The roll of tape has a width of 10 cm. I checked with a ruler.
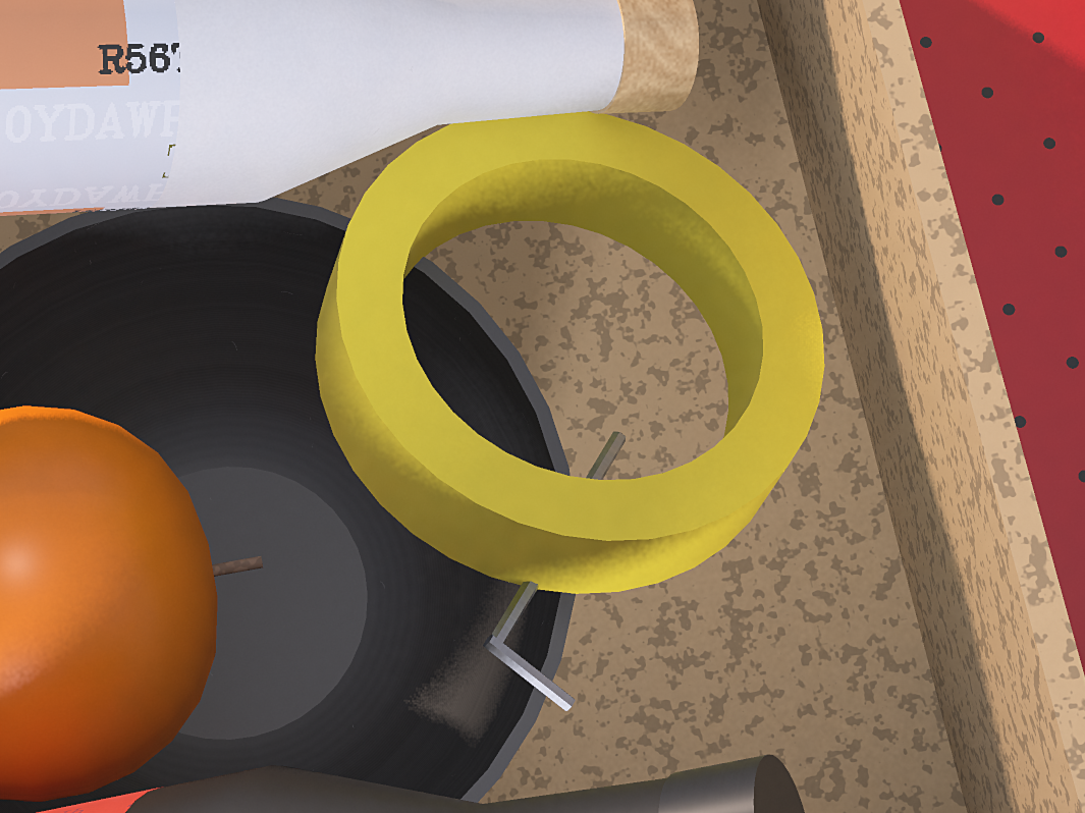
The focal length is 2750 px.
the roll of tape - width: 10 cm
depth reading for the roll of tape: 52.8 cm
